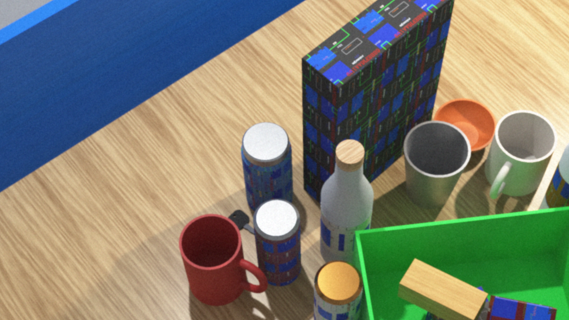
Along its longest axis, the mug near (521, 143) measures 11 cm.
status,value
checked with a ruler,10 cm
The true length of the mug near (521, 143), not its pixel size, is 10 cm.
